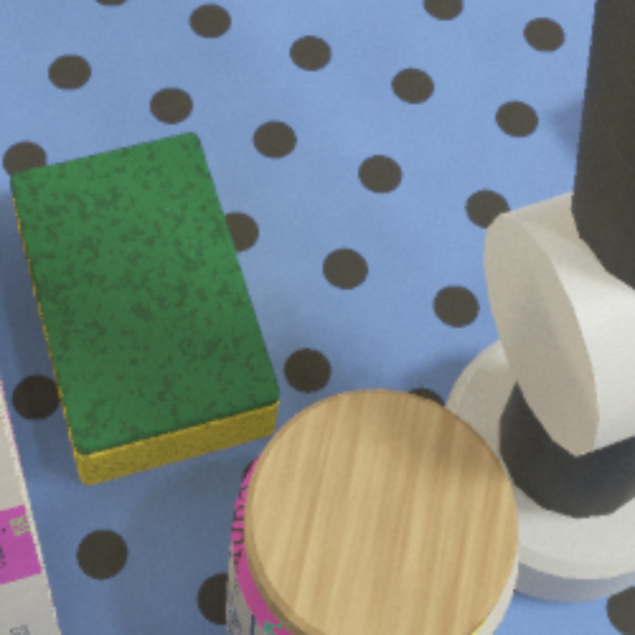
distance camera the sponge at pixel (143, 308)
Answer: 56.6 centimeters.
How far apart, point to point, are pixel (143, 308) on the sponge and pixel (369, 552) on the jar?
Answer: 14.9 centimeters.
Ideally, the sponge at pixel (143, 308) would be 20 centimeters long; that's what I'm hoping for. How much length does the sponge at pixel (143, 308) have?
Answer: 11.2 centimeters.
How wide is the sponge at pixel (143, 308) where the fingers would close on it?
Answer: 7.1 centimeters.
